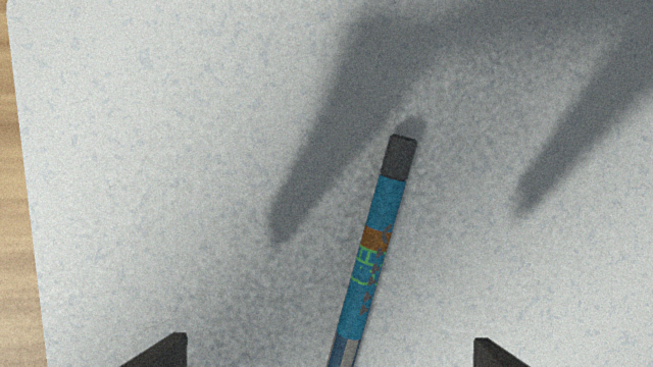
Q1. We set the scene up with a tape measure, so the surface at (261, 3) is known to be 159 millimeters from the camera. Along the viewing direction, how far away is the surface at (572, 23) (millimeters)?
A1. 172 millimeters

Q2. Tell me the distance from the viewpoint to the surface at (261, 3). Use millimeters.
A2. 159 millimeters

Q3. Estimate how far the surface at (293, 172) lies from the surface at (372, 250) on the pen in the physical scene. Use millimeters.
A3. 40 millimeters

